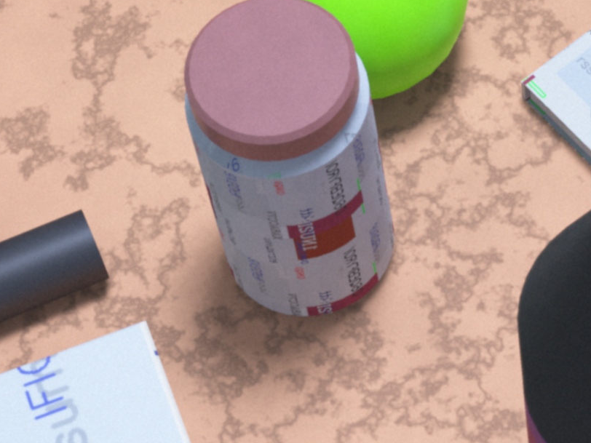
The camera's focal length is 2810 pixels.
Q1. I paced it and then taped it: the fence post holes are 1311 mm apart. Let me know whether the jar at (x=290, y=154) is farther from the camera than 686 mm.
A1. Yes.

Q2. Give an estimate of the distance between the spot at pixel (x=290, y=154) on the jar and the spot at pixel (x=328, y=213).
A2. 42 mm.

